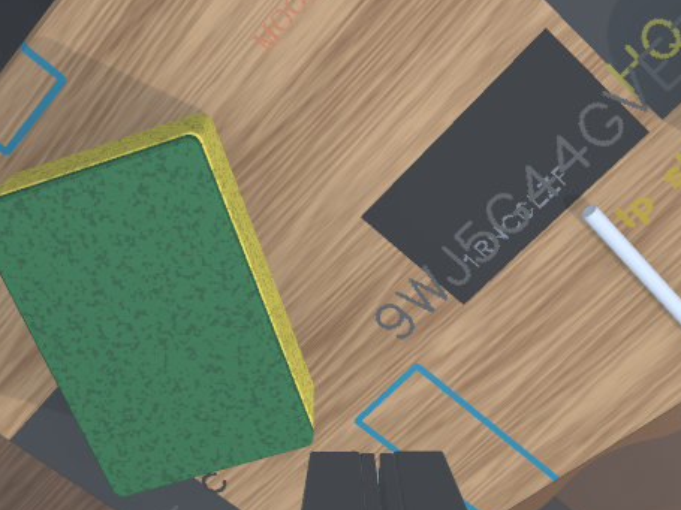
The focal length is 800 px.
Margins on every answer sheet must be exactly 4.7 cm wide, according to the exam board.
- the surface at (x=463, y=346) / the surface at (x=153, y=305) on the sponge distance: 11.3 cm
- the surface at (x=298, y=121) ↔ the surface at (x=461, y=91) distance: 5.3 cm
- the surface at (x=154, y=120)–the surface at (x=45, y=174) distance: 3.8 cm
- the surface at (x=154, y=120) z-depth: 25.3 cm
